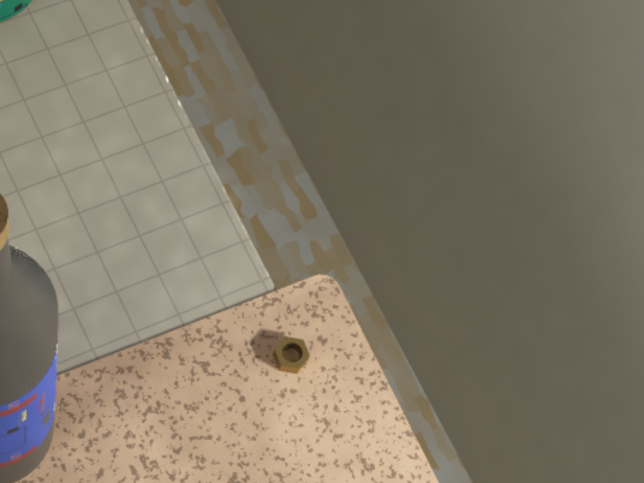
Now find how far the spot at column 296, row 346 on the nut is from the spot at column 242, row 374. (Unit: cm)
Looks like 3.7cm.
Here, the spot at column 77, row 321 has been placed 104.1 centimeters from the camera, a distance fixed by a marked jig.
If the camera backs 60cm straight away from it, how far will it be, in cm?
That comes to 164.1cm.
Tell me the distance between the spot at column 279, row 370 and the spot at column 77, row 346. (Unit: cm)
12.3cm
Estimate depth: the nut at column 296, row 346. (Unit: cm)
The camera is 104.9cm from the nut at column 296, row 346.
